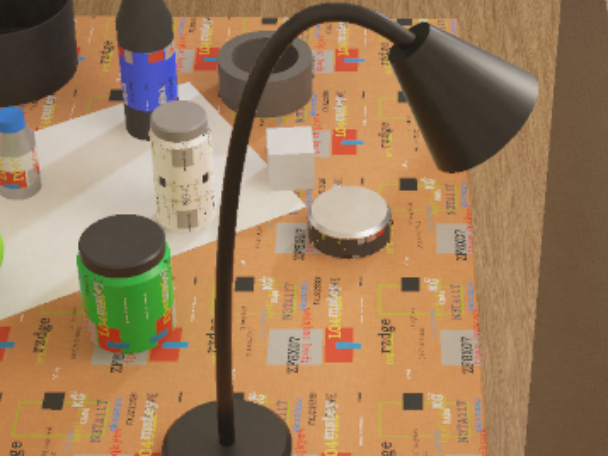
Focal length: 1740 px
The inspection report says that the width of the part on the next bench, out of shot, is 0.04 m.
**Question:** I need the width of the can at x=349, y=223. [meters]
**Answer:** 0.08

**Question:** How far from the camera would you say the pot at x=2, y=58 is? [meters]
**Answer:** 1.92

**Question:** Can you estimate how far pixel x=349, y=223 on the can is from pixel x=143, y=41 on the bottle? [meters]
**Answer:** 0.3

